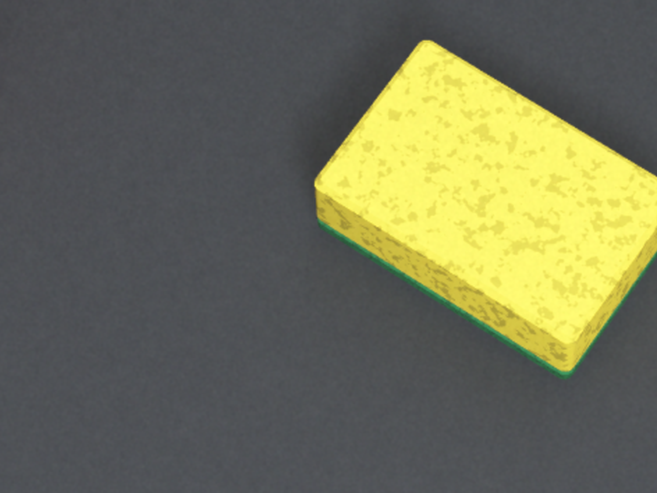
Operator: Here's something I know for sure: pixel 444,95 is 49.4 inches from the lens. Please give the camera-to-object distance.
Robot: 49.4 inches
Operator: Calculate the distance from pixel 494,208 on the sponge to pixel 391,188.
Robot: about 1.5 inches
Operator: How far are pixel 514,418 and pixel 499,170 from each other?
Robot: about 3.6 inches
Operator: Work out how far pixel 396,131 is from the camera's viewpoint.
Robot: about 49.2 inches
